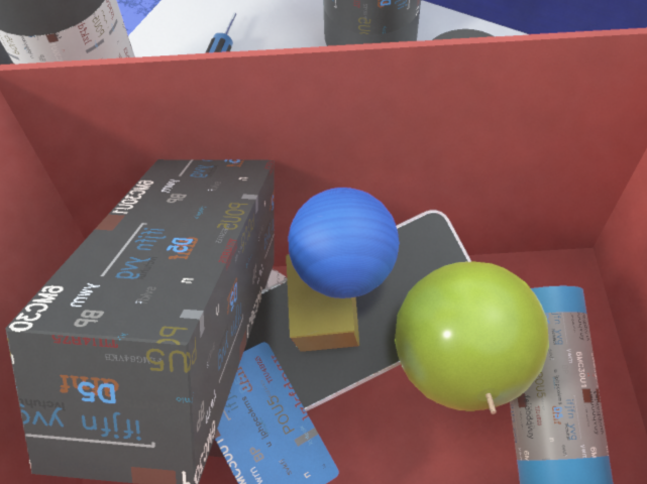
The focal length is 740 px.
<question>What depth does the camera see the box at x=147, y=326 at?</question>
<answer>28 cm</answer>
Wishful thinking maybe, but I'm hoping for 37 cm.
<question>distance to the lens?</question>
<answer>28 cm</answer>
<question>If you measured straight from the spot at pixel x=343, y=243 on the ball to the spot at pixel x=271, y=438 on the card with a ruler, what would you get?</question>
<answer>12.7 cm</answer>
